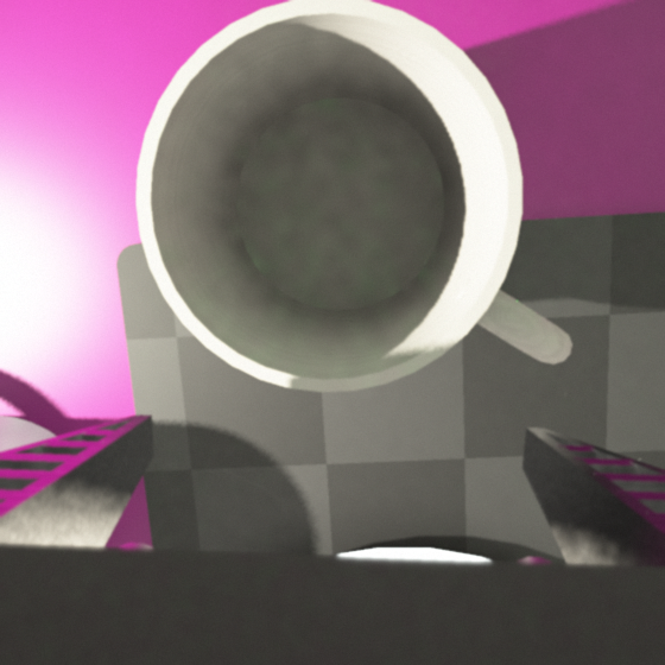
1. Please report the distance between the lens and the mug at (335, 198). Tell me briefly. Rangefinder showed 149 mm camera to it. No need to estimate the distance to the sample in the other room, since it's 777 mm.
The mug at (335, 198) sits 149 mm from the camera.
